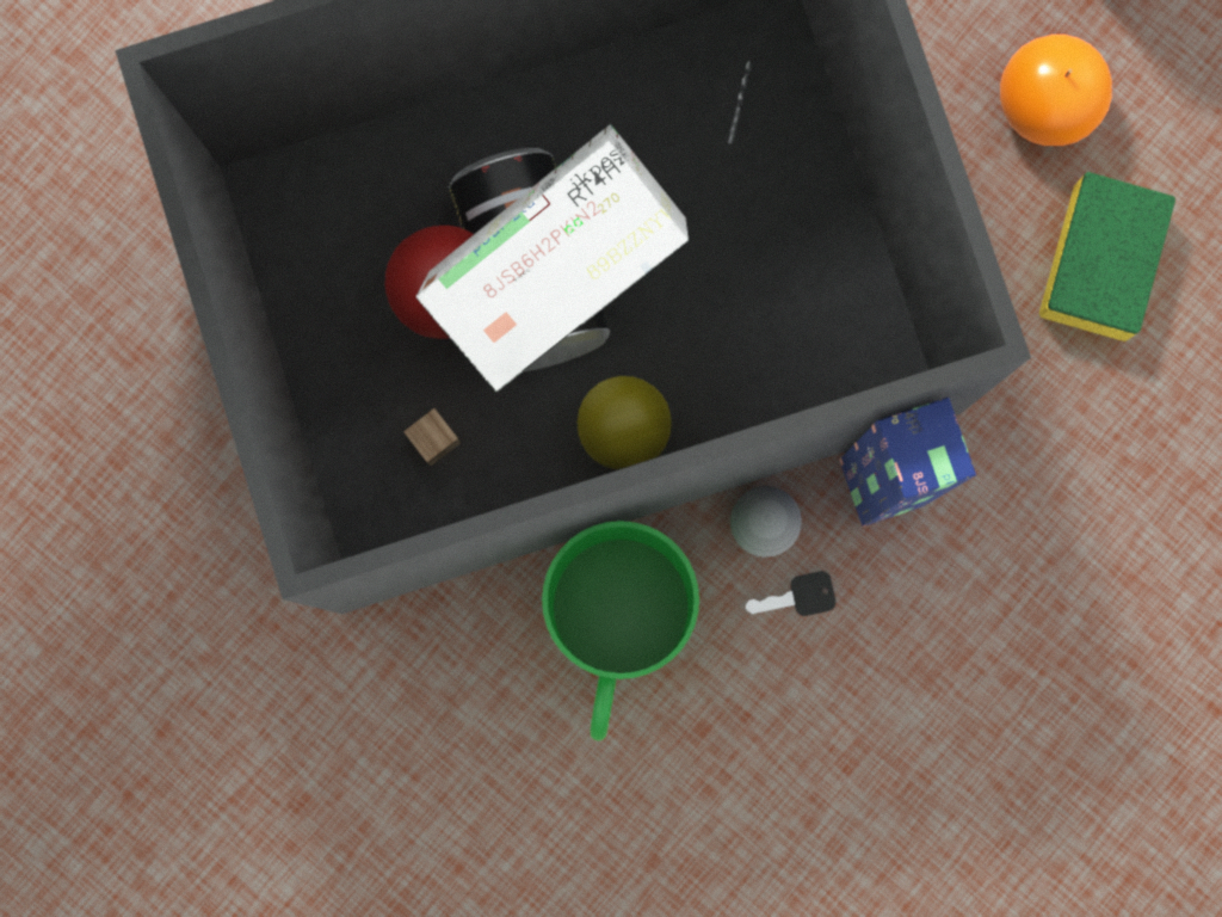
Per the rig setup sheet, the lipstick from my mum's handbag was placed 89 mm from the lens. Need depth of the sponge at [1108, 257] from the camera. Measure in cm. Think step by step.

Actual size ~ 9.2 cm
Endpoints: (1087, 329), (1127, 183)
Size in the image = sqrt((1127 - 1087)**2 + (329 - 183)**2) = 151 px
Focal length ~ 2040 px
Distance from the camera = focal length * actual size / size in the image = 2040 * 9.2 / 151 = 124.3 cm
